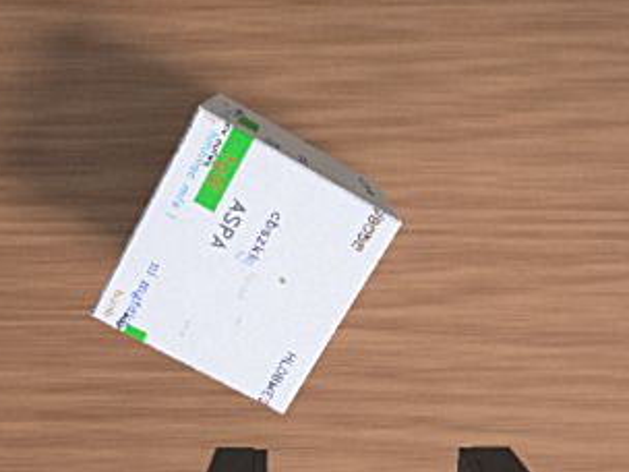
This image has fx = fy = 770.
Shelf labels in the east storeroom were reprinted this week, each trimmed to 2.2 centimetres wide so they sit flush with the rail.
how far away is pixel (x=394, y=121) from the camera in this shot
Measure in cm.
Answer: 25.7 centimetres
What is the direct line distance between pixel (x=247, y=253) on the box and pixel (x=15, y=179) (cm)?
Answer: 10.3 centimetres
